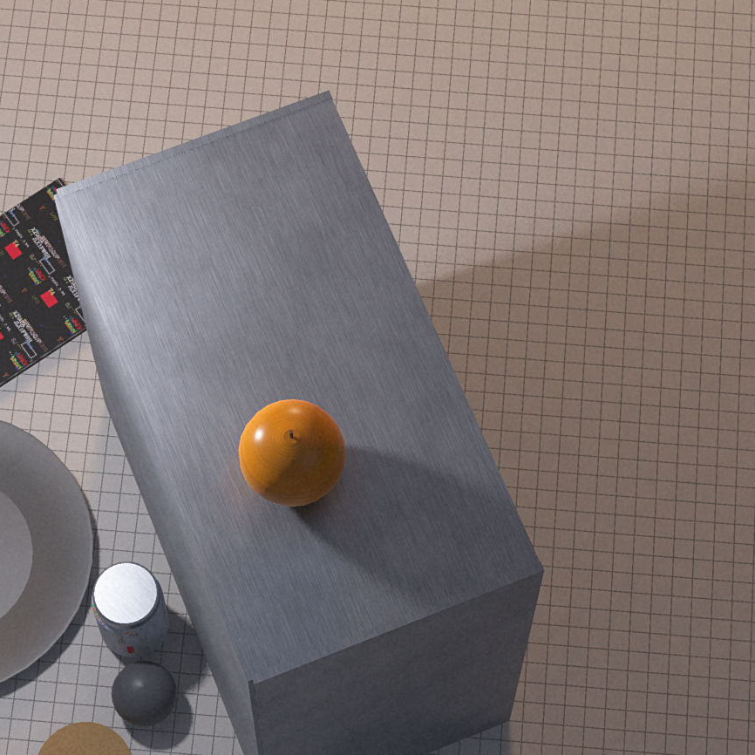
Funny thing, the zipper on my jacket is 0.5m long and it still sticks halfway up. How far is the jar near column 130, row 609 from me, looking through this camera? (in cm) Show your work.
True span ~ 5.9 cm
Edges: (97, 620), (163, 598)
Apparent span = sqrt((163 - 97)**2 + (620 - 598)**2) = 70 px
Focal length ~ 2710 px
Distance from the camera = focal length * true span / apparent span = 2710 * 5.9 / 70 = 228.4 cm
